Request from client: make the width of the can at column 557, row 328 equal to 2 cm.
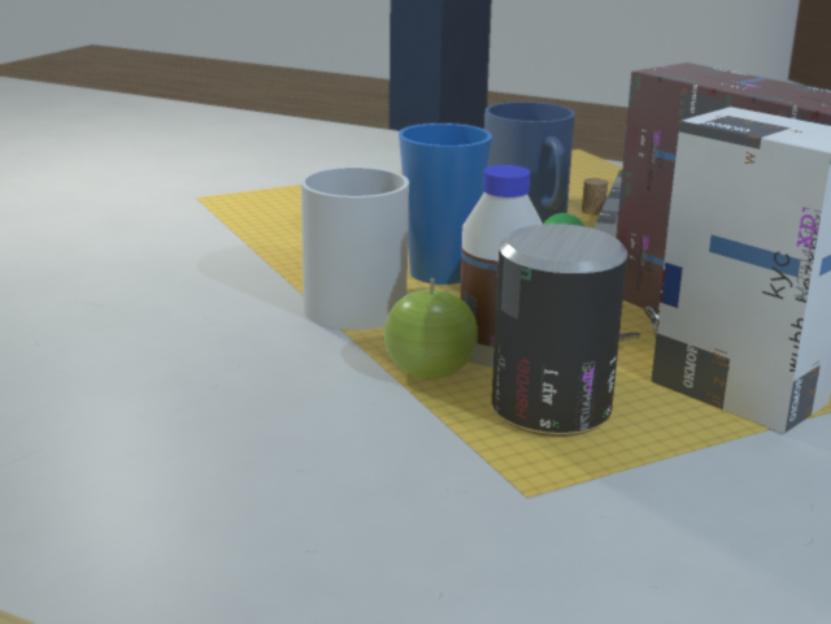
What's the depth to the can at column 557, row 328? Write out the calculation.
Physical span ~ 7.2 cm
Endpoints: (494, 326), (619, 333)
Apparent span = sqrt((619 - 494)**2 + (333 - 326)**2) = 125 px
Focal length ~ 1120 px
Depth = focal length * physical span / apparent span = 1120 * 7.2 / 125 = 64.5 cm
